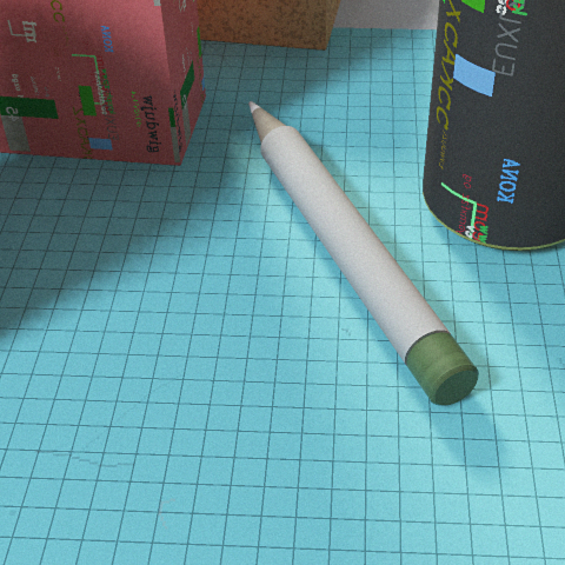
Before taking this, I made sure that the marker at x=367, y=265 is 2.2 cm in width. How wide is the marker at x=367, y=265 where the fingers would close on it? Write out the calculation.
Actual size ≈ 2.2 cm (as stated)
No estimate is needed, so the answer is 2.2 cm.
